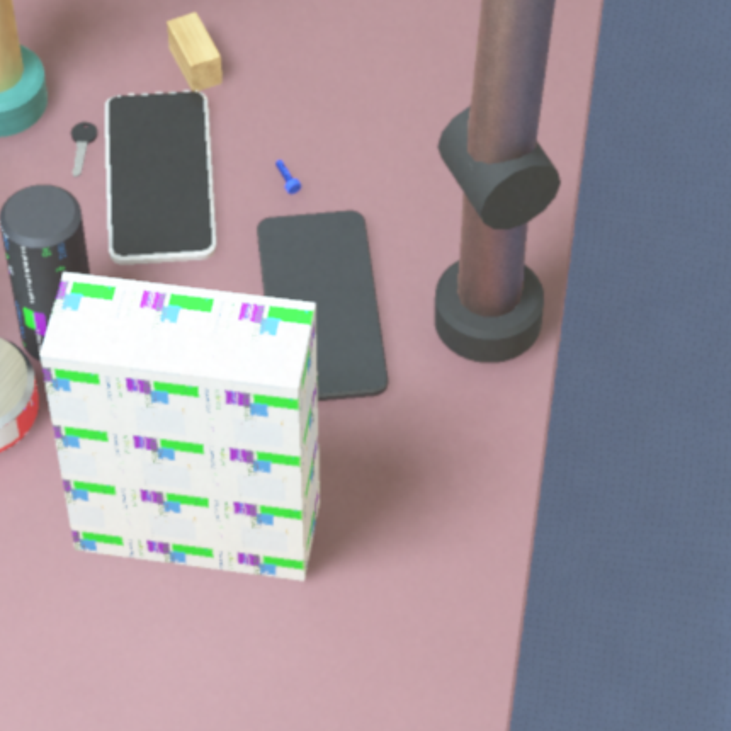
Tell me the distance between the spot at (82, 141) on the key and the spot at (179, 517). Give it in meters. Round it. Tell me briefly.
About 0.4 m, straight-line.
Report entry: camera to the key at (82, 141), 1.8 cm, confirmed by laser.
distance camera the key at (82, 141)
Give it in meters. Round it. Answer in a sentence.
It looks closer to 1.8 m, so I'd double-check that 1.8 cm.
